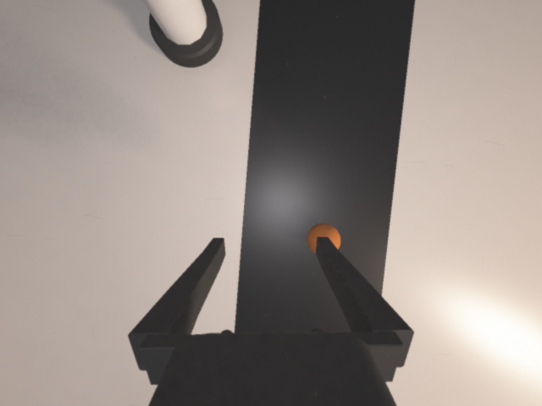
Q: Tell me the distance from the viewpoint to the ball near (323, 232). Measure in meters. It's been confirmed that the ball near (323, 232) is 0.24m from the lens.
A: 0.24
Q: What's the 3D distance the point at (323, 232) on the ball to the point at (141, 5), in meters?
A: 0.39
